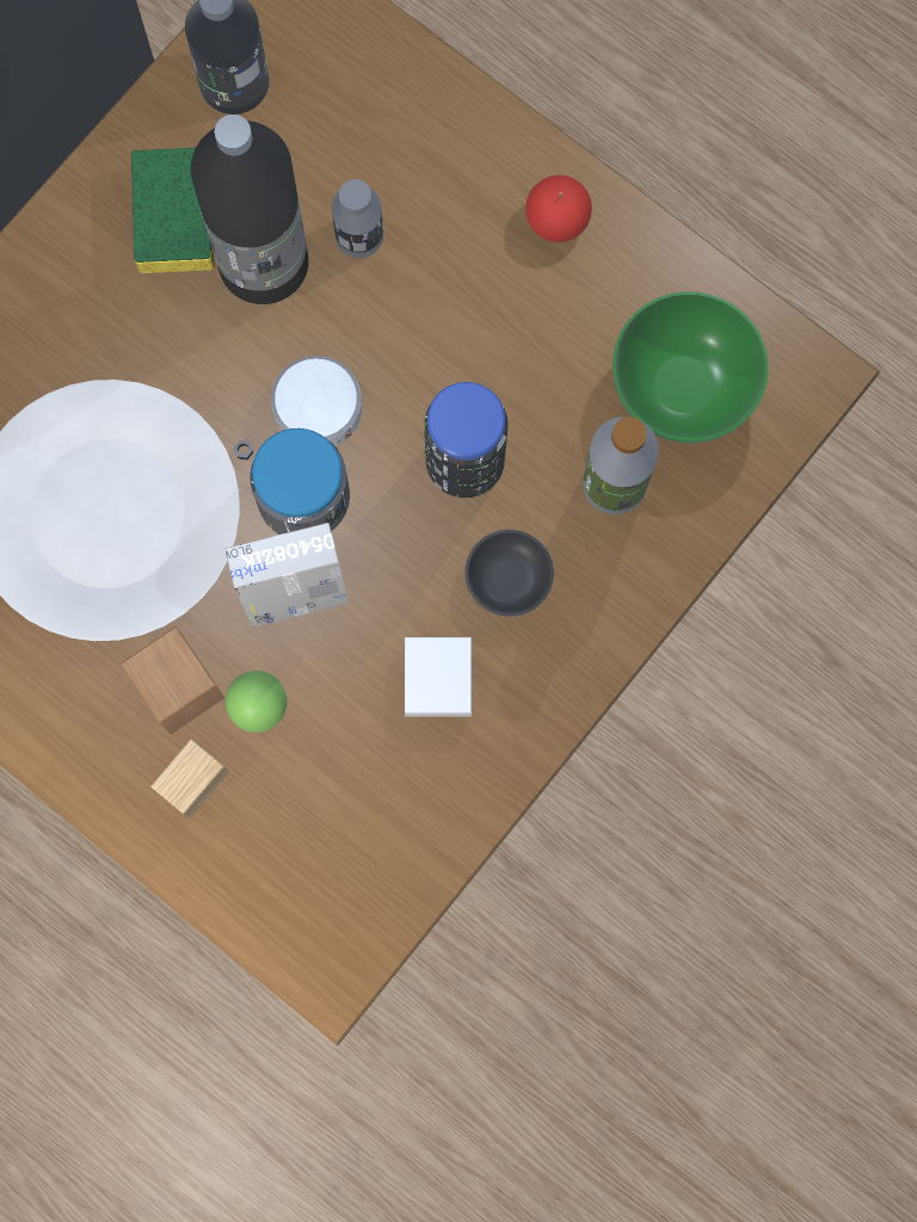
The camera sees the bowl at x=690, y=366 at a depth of 211 cm.
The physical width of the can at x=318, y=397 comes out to 9 cm.
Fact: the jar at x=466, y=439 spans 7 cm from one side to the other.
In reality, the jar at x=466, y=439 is 7 cm wide.
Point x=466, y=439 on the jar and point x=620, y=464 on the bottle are 13 cm apart.
